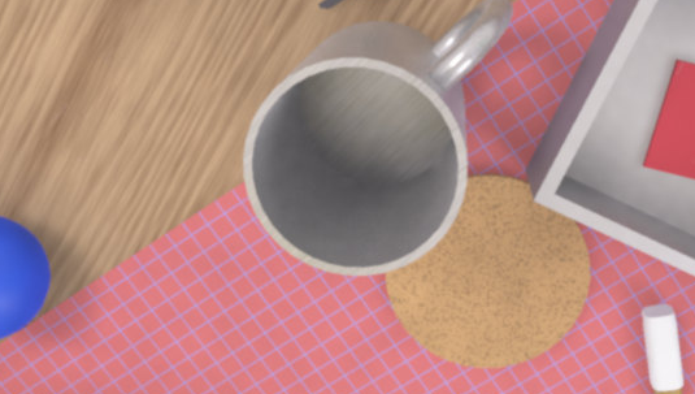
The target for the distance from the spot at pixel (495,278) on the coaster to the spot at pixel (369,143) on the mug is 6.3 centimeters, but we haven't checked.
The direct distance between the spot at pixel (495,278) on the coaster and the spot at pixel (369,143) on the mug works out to 8.5 centimeters.
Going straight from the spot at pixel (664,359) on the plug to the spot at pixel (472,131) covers 13.6 centimeters.
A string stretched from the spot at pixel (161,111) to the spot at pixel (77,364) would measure 13.6 centimeters.
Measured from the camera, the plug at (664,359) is 44.1 centimeters away.
